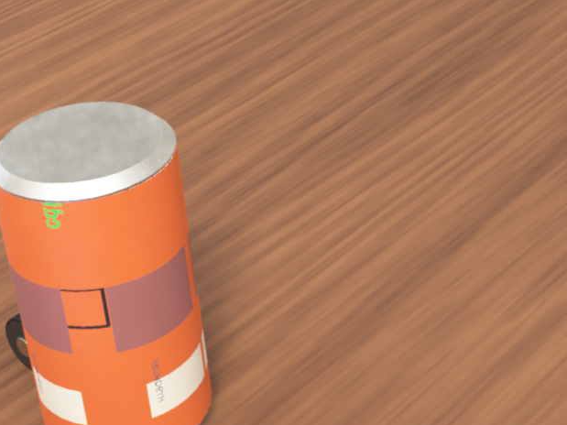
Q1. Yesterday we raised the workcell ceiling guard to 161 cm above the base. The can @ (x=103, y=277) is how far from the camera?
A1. about 48.3 cm

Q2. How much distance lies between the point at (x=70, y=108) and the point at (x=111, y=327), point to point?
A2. about 8.2 cm

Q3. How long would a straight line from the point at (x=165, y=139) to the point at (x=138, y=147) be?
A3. about 1 cm

